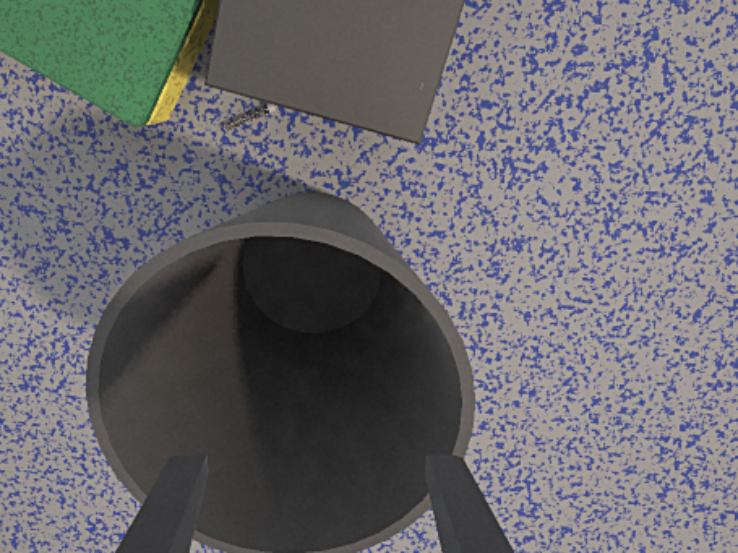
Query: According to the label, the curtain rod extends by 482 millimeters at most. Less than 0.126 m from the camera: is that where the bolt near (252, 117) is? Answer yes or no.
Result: no
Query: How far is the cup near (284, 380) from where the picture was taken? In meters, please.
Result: 0.196
